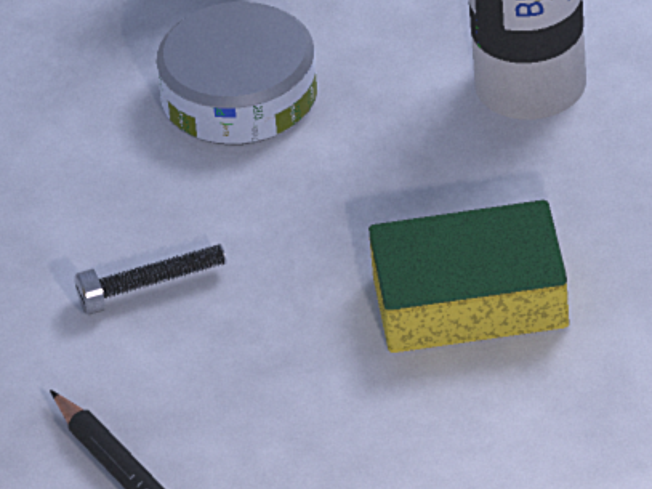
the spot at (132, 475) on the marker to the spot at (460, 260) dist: 0.21 meters
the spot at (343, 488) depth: 2.79 meters
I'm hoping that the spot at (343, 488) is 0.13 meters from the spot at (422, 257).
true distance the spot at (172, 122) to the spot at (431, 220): 0.19 meters
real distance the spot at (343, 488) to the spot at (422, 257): 0.14 meters
